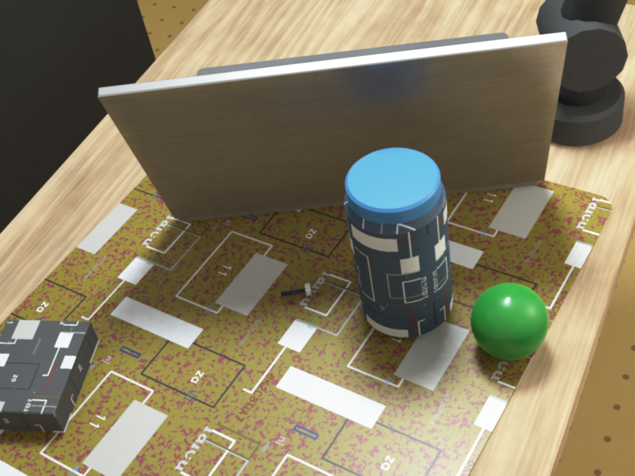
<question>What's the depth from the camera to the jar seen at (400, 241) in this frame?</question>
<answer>26 inches</answer>
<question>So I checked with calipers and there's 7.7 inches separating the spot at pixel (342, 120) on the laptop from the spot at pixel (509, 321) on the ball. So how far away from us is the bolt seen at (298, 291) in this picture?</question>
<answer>30.8 inches</answer>
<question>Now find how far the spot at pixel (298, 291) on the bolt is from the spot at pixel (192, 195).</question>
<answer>5.1 inches</answer>
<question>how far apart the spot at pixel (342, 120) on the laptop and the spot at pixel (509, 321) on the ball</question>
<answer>7.7 inches</answer>
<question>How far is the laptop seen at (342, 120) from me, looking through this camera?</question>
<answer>28.6 inches</answer>
